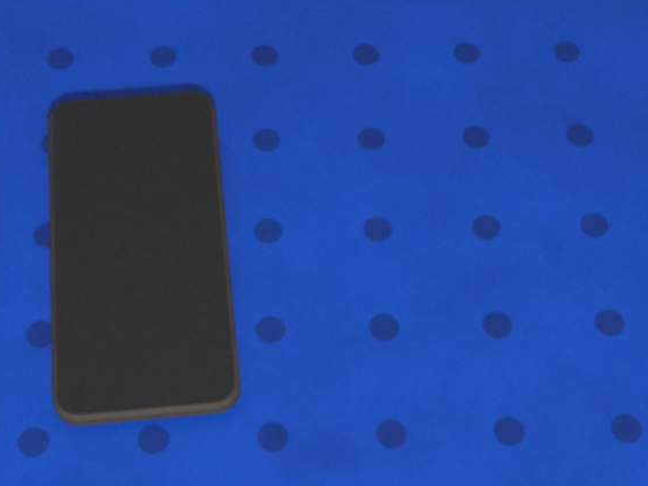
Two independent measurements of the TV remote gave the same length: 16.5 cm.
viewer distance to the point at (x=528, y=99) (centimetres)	59.1
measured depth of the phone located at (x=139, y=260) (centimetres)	53.6
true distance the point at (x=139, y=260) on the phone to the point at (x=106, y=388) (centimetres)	5.6
